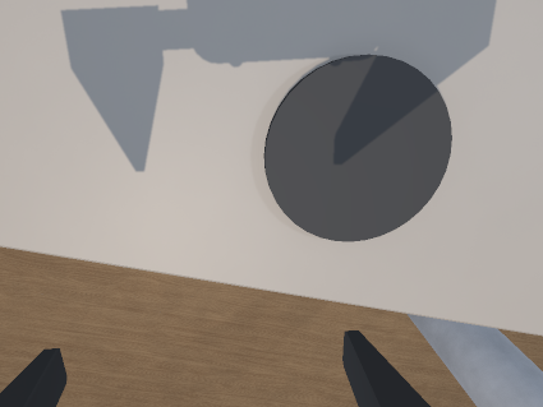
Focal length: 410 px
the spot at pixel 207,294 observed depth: 38 inches
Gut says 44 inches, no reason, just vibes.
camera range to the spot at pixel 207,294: 38 inches
